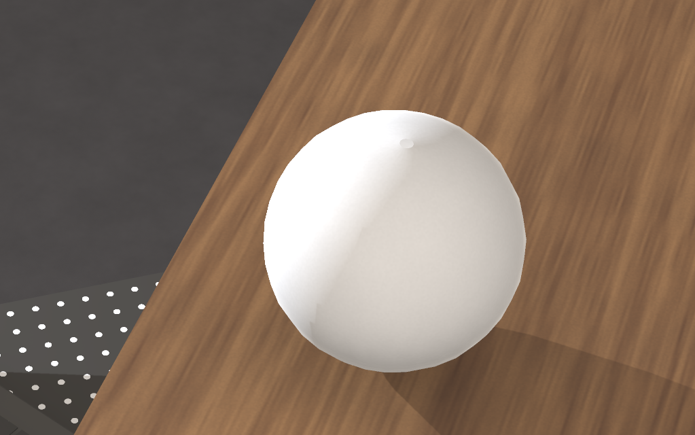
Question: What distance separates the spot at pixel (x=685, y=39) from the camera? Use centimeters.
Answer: 68.7

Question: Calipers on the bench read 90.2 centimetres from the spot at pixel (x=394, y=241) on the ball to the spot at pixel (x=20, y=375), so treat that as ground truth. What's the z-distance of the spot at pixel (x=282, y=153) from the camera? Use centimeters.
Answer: 63.8

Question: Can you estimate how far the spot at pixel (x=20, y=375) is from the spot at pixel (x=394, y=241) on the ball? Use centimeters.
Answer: 90.2

